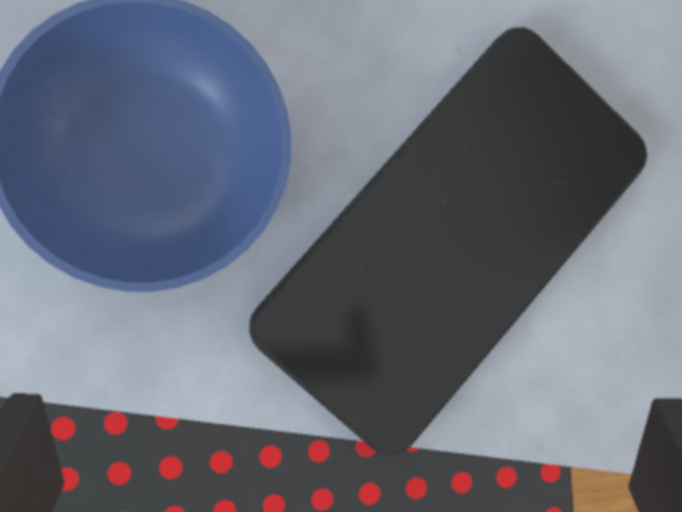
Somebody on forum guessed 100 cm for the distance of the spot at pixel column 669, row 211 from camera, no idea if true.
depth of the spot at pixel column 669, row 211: ~29.4 cm
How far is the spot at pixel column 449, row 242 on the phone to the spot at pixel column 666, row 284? ~9.3 cm
